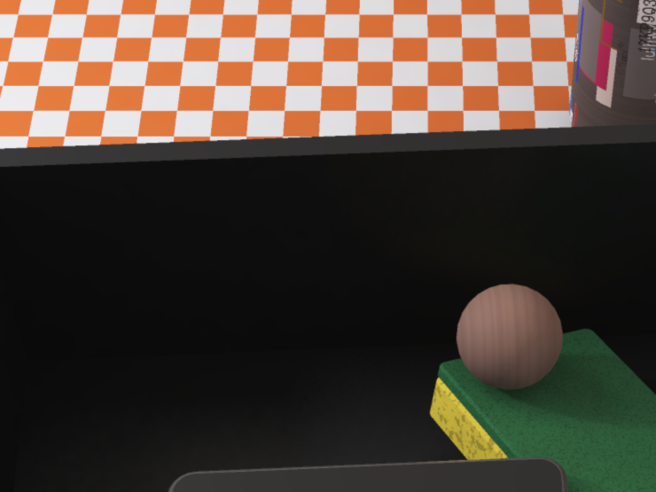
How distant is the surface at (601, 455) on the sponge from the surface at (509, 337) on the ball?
5.5 centimetres

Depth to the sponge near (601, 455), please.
63.9 centimetres

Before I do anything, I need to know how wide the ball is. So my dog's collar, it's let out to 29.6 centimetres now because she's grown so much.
3.9 centimetres

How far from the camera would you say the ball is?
63.4 centimetres

